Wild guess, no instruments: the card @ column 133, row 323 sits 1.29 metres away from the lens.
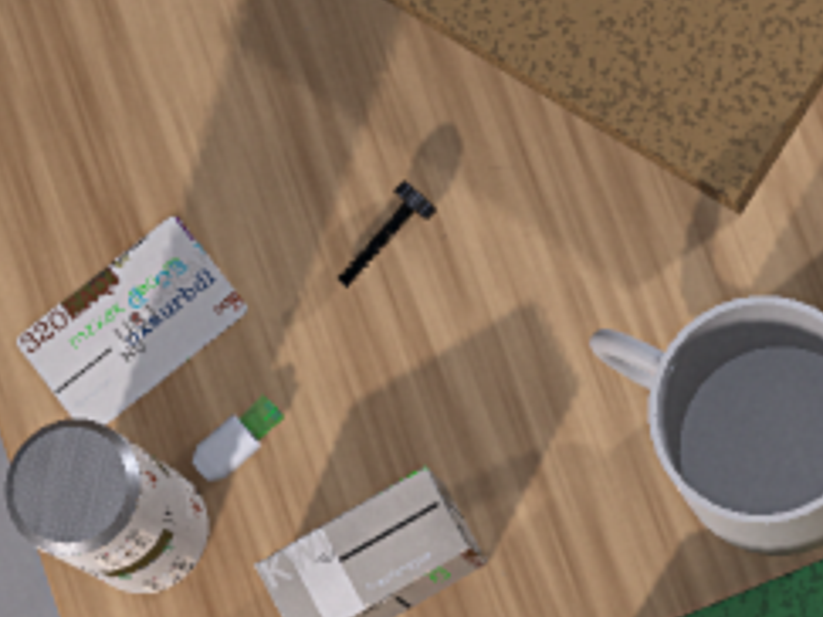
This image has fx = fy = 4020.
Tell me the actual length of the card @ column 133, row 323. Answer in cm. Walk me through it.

Depth ≈ 170.0 cm
Endpoints: (51, 389), (213, 261)
Size in the image = √((213 - 51)² + (389 - 261)²) = 206 px
Actual size = depth × size in the image / focal length = 170.0 × 206 / 4020 = 8.7 cm
